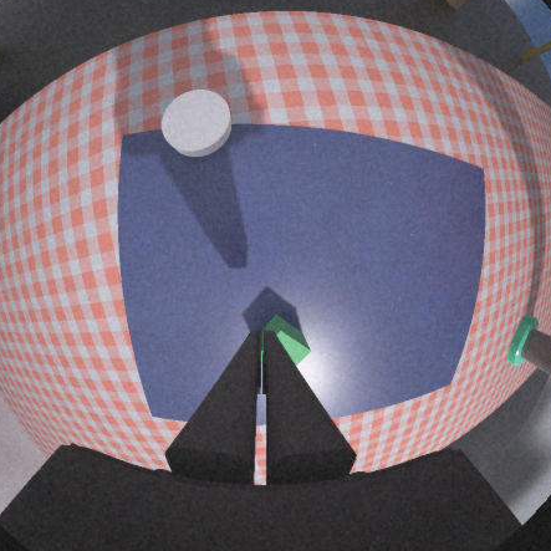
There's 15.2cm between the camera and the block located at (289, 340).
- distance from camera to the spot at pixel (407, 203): 16.8cm
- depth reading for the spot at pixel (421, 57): 13.6cm
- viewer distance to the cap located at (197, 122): 12.5cm
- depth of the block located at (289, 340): 15.2cm
